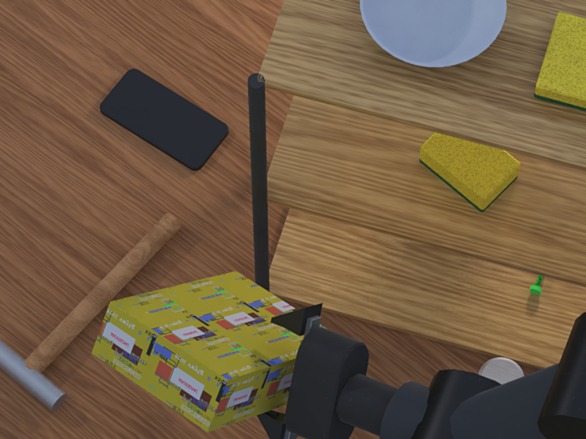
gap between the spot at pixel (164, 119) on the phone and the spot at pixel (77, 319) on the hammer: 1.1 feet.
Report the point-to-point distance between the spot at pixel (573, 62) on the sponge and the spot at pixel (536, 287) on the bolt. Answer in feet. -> 2 feet
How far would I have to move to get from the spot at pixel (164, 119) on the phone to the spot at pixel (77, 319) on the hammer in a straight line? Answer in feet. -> 1.1 feet
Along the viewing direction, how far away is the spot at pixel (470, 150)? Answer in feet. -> 8.5 feet
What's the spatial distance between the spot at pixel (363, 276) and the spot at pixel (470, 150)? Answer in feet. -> 1.2 feet
